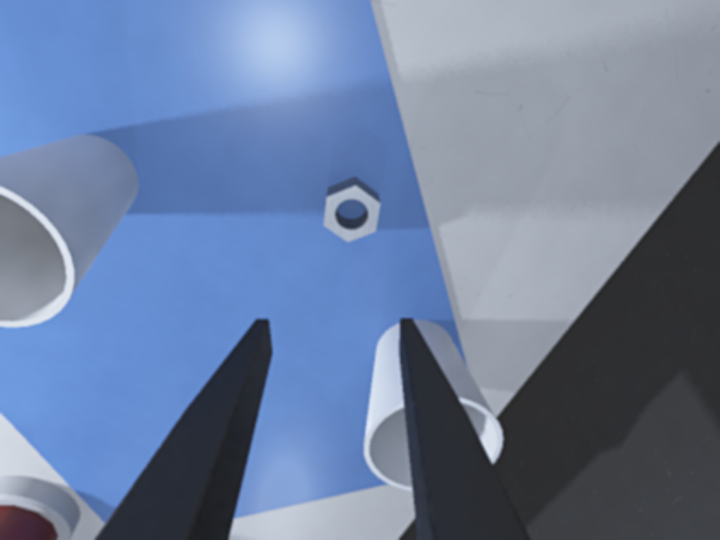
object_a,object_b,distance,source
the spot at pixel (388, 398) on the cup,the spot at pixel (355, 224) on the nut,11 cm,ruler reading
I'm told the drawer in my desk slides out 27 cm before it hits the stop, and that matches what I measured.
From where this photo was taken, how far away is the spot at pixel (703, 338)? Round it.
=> 46 cm.
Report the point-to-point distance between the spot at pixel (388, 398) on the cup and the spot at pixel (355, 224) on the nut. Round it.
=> 11 cm.
